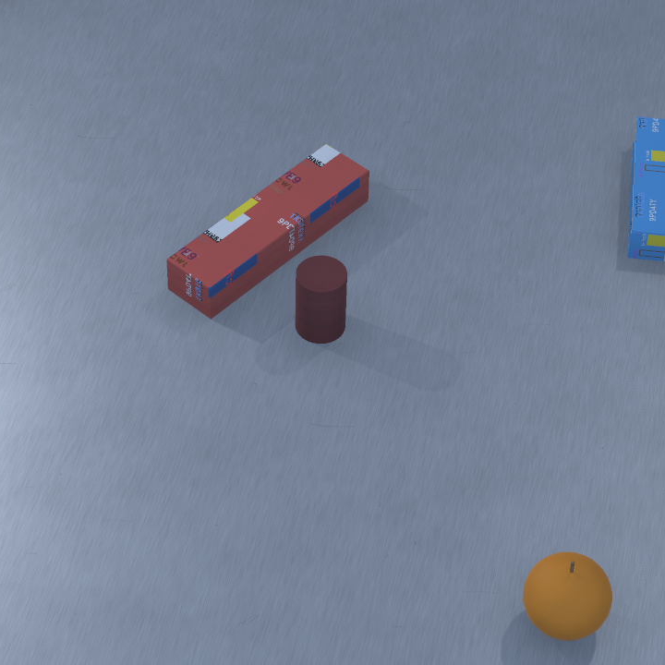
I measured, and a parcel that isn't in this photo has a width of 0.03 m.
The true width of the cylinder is 0.04 m.
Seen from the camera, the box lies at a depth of 1.76 m.
